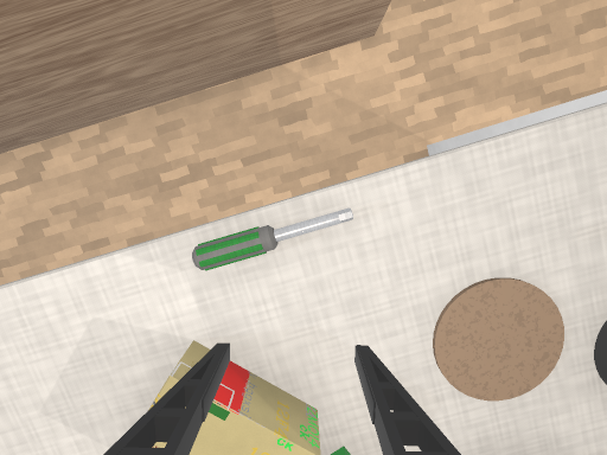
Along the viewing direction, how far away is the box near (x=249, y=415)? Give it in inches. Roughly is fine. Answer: 8 inches
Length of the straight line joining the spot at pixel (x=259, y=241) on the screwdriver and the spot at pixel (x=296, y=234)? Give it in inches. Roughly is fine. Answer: 1 inch
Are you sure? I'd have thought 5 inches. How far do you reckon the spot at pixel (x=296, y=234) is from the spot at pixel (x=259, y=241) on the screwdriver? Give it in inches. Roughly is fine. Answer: 1 inch
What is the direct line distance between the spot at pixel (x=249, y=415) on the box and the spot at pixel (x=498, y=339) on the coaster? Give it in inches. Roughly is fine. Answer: 8 inches
